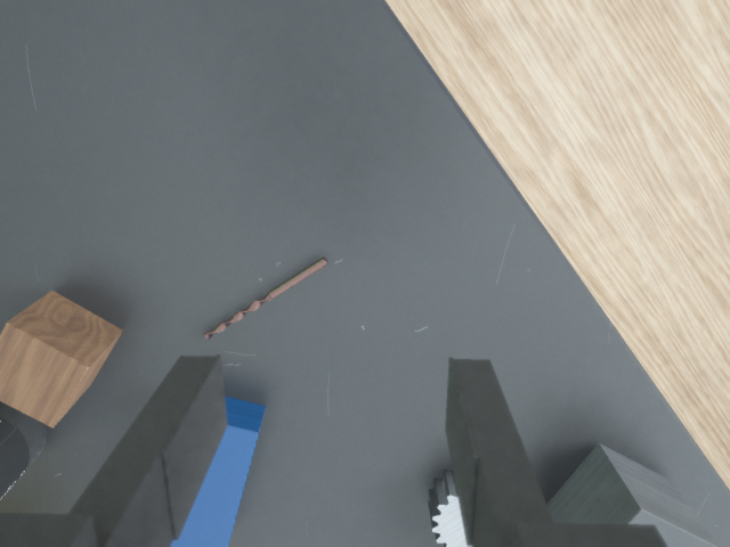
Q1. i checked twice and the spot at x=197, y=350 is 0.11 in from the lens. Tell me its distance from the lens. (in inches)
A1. That 0.11 in doesn't fit this picture. I'd estimate 9.9 in.

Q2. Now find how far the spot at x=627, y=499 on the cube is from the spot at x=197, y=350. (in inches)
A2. 7.8 in

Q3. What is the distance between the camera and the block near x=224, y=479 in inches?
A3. 9.8 in

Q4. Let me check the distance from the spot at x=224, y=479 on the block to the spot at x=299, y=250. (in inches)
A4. 4.3 in

